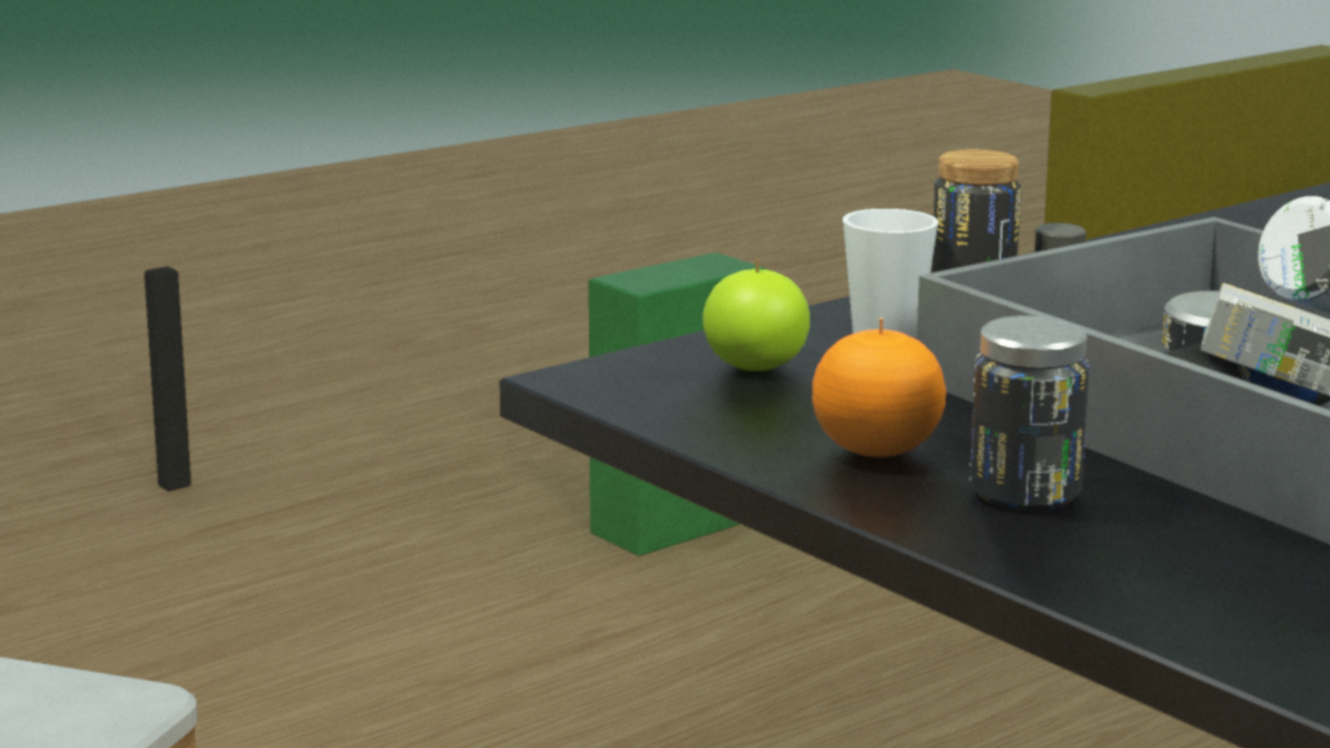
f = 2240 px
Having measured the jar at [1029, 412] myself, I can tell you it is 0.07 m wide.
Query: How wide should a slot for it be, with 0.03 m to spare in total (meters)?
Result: 0.1
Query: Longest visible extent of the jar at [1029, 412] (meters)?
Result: 0.12
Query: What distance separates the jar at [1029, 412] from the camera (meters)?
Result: 1.37
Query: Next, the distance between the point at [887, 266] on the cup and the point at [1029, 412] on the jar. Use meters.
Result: 0.33
